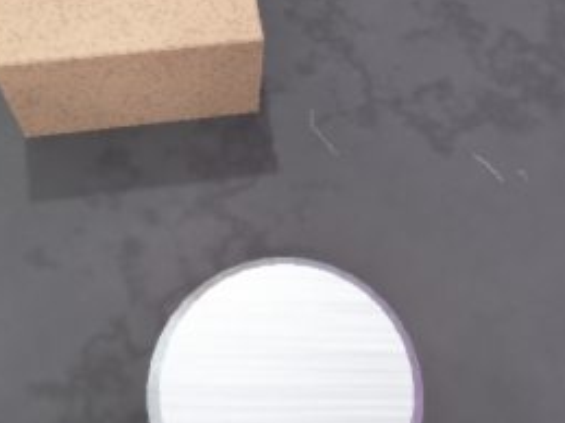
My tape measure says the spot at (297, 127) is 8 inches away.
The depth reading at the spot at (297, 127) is 8 inches.
